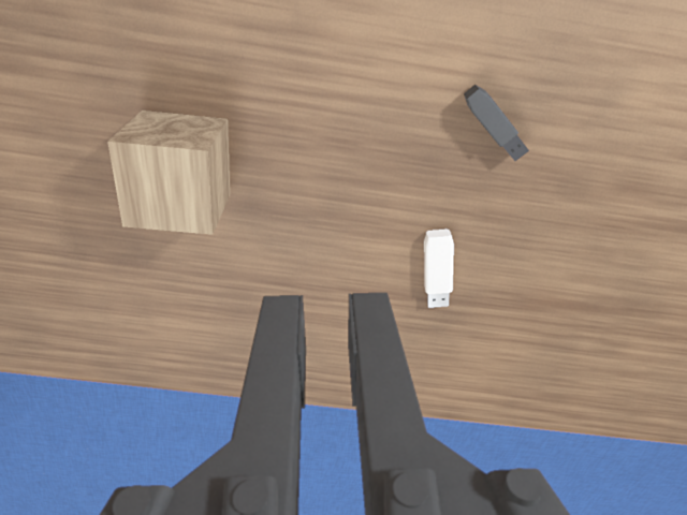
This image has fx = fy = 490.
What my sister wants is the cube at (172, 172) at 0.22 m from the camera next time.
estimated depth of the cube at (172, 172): 0.205 m.
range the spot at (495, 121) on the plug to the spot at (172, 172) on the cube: 0.144 m.
